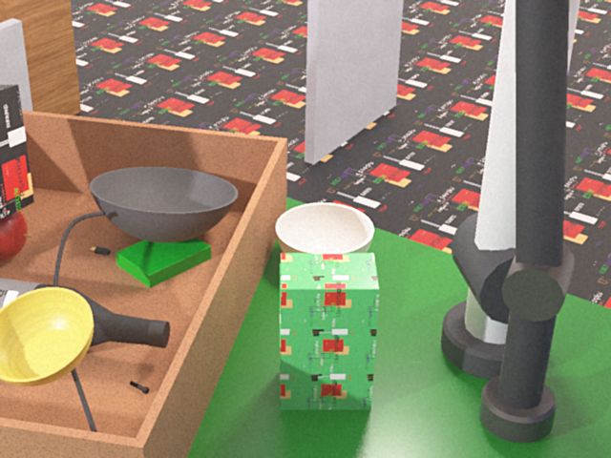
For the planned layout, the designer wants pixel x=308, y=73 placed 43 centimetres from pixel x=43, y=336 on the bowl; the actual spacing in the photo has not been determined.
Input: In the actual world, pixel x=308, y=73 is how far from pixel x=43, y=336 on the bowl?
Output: about 213 centimetres
